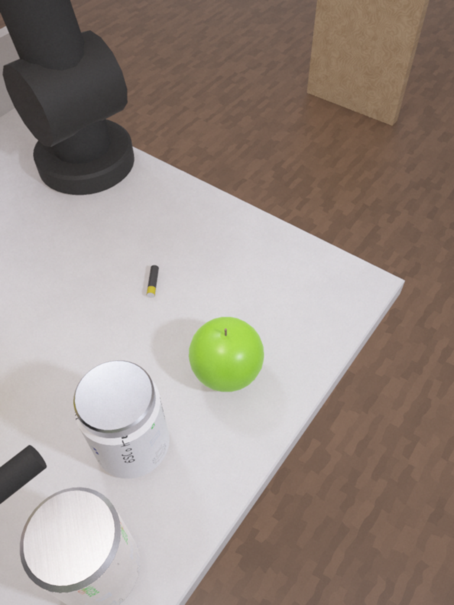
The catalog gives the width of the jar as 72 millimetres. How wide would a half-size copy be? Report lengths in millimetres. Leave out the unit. 36
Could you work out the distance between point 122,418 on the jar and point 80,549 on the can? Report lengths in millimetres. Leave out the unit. 104
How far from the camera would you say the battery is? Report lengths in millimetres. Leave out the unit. 680
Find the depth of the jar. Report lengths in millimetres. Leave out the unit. 466
